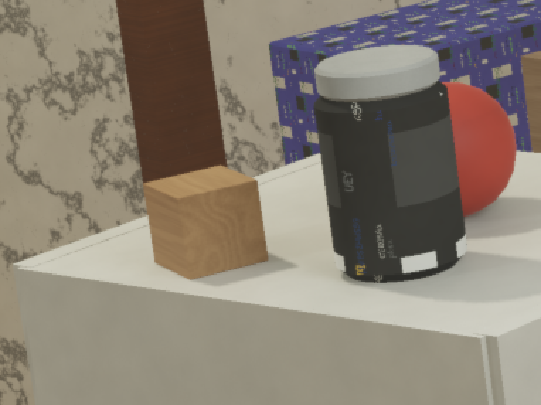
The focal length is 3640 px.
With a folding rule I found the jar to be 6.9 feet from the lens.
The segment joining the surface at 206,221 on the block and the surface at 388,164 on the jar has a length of 0.5 feet.
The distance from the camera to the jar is 6.9 feet.
